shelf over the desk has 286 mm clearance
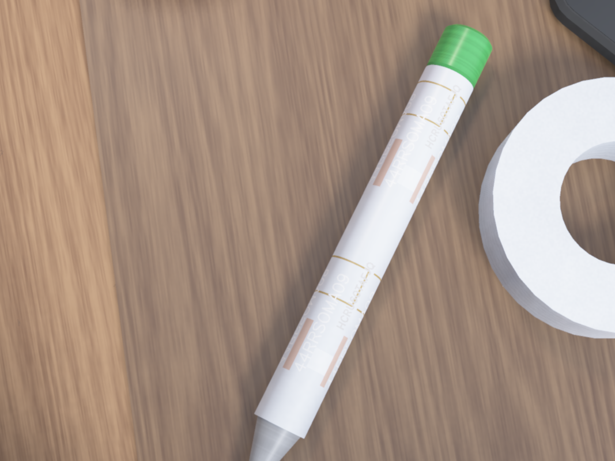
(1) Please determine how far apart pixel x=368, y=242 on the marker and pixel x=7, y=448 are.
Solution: 105 mm
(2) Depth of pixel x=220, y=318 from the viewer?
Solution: 280 mm
